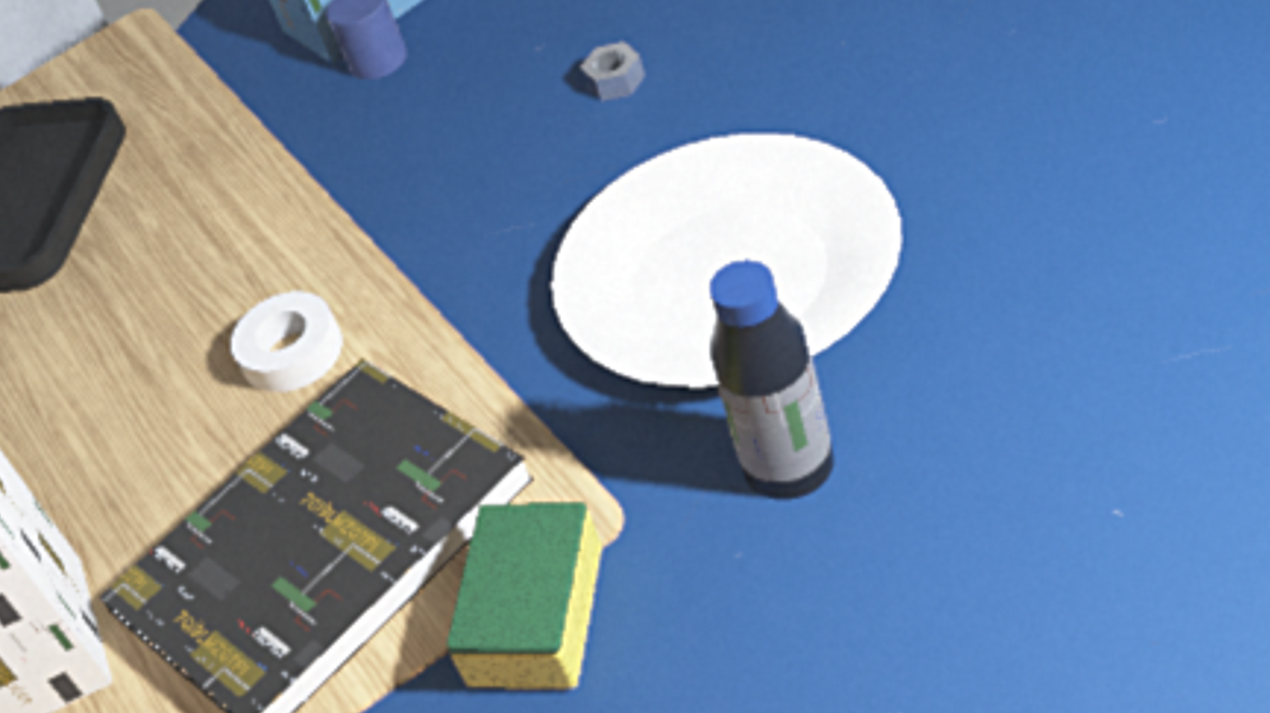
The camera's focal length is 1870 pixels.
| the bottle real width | 45 mm. |
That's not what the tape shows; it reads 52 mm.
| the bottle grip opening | 52 mm. |
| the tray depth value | 1486 mm. |
